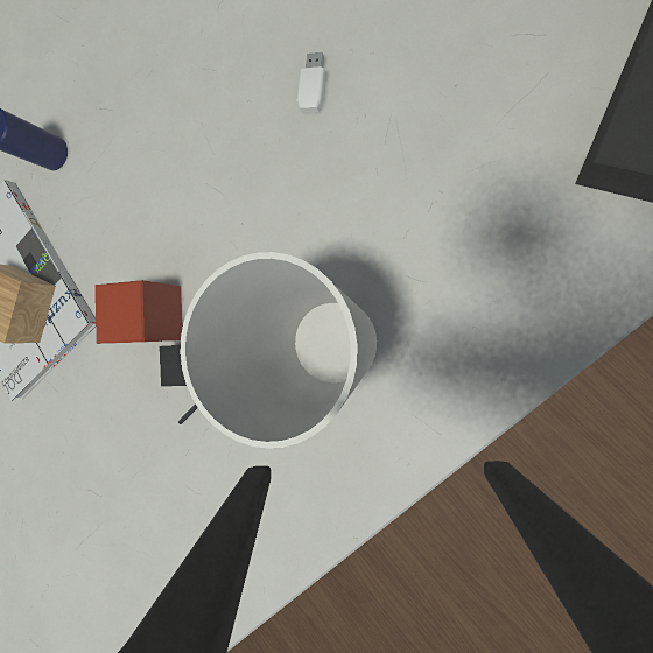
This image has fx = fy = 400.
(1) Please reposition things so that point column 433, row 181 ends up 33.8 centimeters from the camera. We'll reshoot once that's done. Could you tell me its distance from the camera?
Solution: 27.4 centimeters.
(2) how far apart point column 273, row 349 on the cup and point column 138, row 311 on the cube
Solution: 10.7 centimeters.
